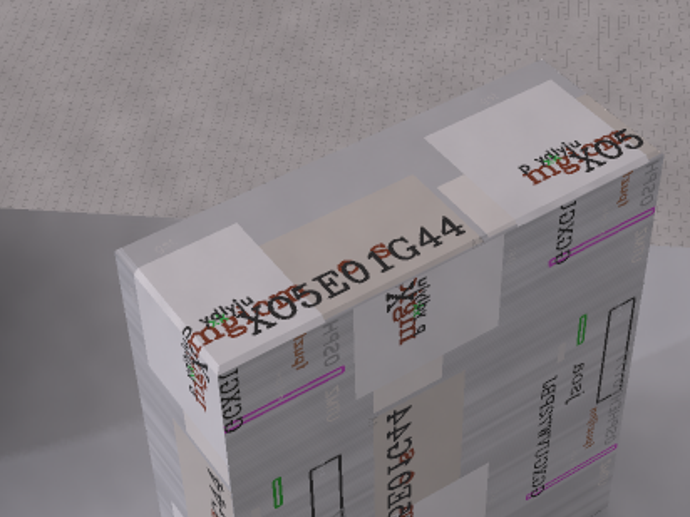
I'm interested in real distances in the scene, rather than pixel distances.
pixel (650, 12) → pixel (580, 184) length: 145.1 centimetres
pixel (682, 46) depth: 158.6 centimetres
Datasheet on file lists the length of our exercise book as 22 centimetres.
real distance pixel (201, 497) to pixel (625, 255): 7.4 centimetres
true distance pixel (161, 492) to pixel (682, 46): 140.4 centimetres
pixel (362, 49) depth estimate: 159.5 centimetres
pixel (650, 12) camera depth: 162.8 centimetres
